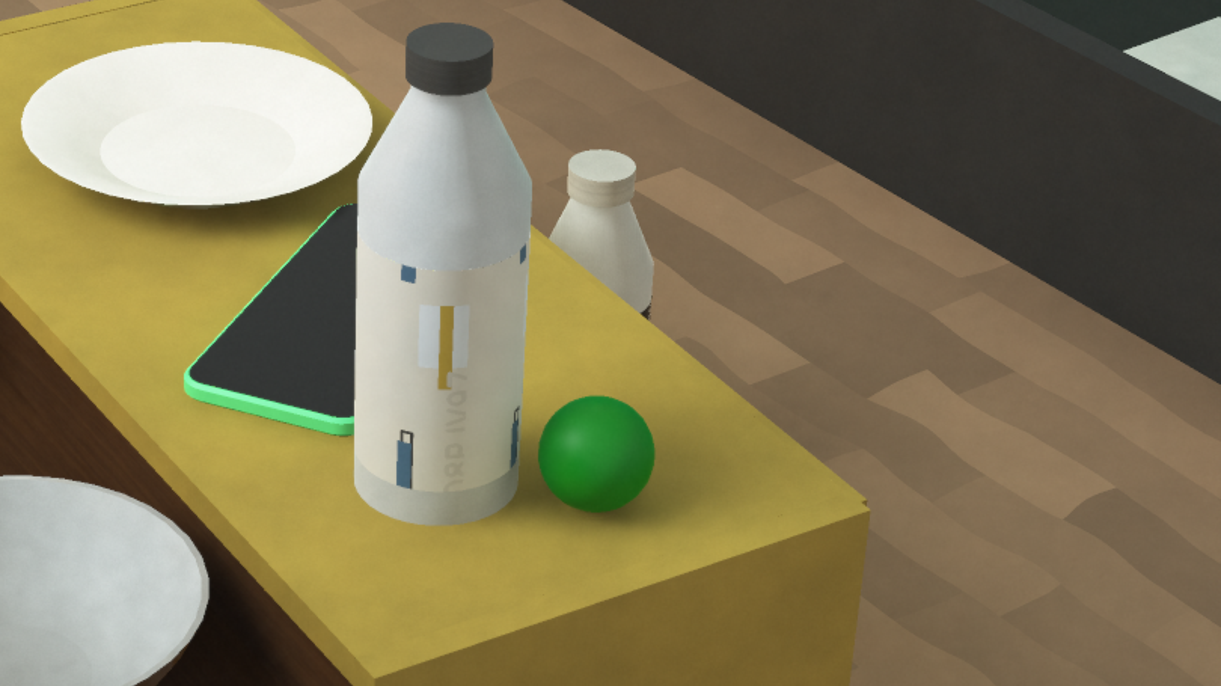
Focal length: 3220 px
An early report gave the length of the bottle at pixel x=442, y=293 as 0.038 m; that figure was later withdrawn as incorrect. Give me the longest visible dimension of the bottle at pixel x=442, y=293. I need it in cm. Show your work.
Depth ≈ 114.3 cm
Opposite edges: (438, 525), (447, 23)
Span in pixels = sqrt((447 - 438)^2 + (525 - 23)^2) = 502 px
Physical span = depth * span in pixels / focal length = 114.3 * 502 / 3220 = 17.8 cm
